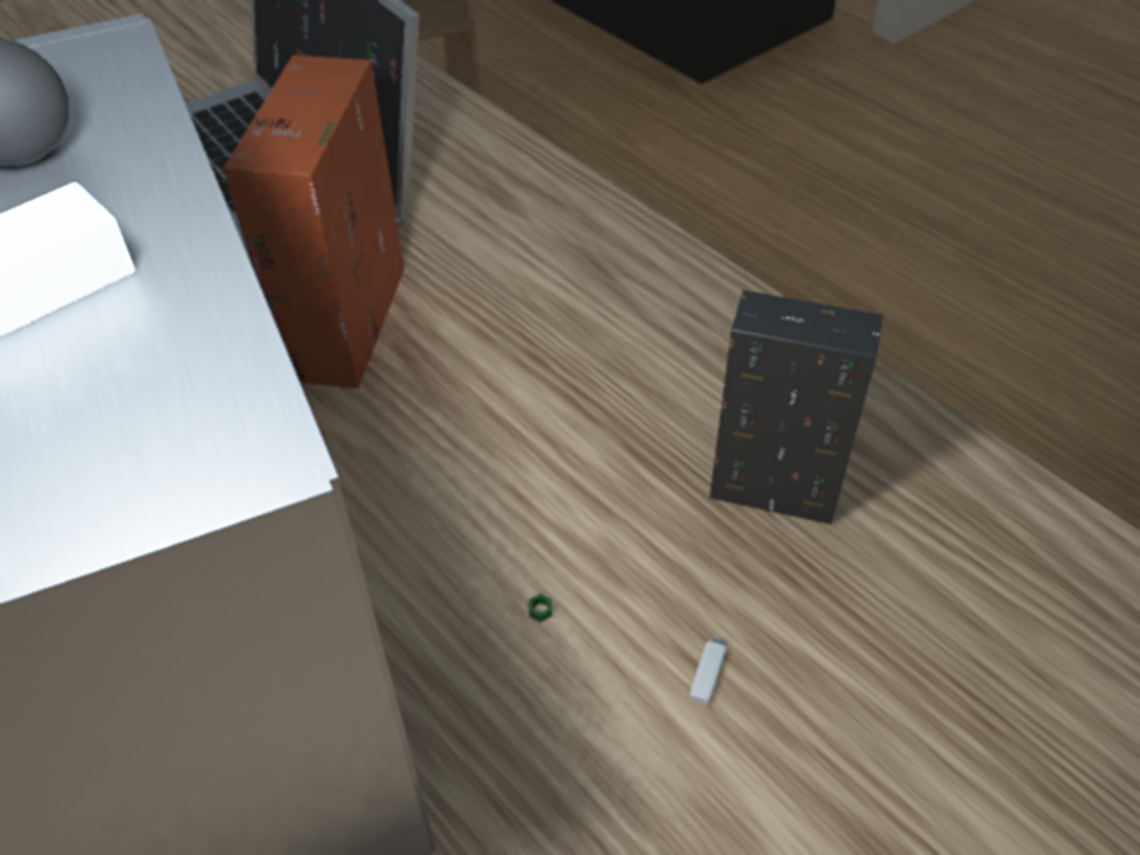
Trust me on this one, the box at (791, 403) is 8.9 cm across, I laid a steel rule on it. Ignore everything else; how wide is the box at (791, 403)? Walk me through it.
Actual span = 8.9 cm (from the question)
Answer: 8.9 cm
